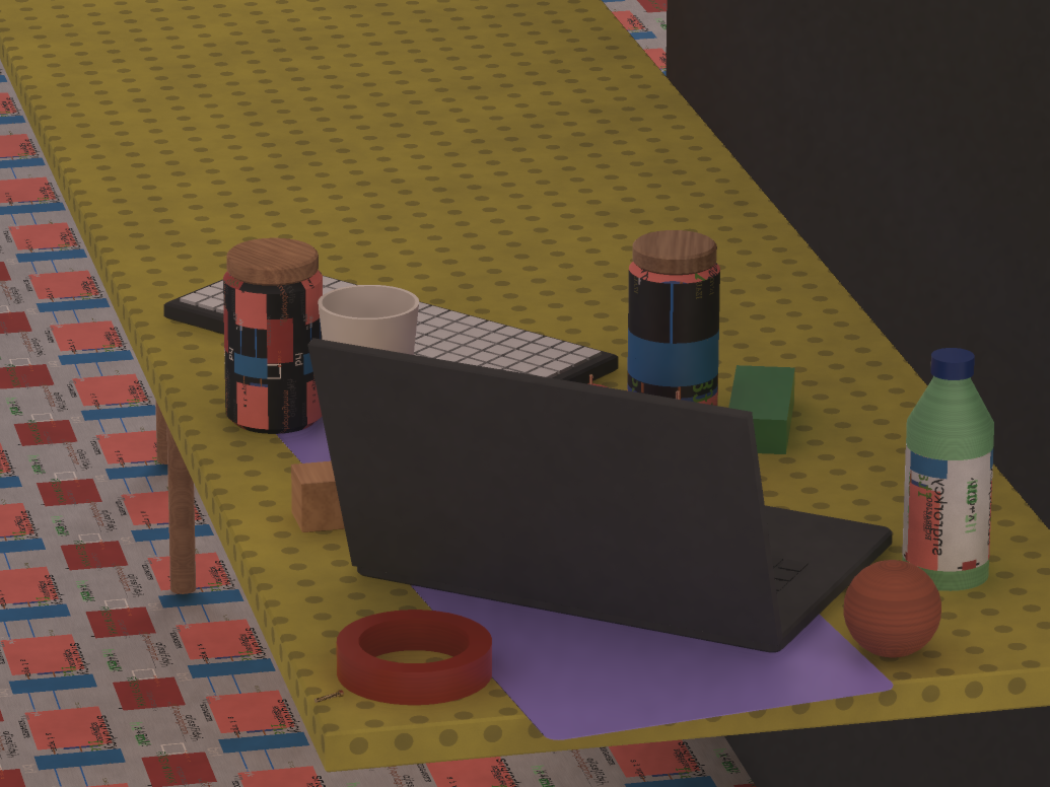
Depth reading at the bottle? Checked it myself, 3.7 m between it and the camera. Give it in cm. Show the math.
Distance from the camera = 370.0 cm (as stated)
So the depth is 370.0 cm.
